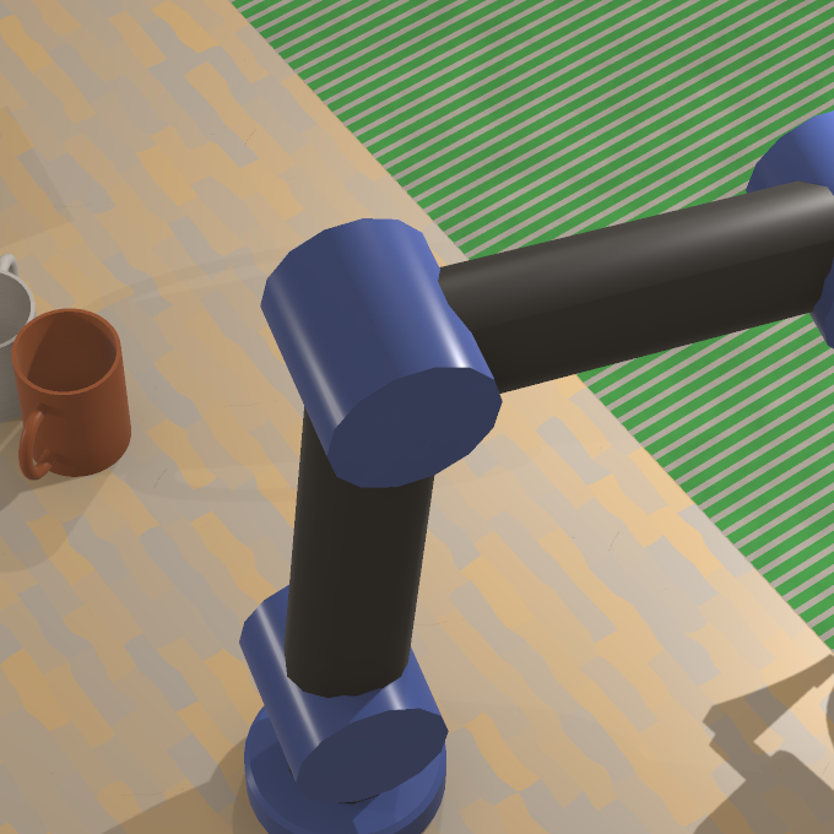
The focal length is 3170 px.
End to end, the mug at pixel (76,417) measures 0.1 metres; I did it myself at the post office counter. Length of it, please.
0.1 metres.

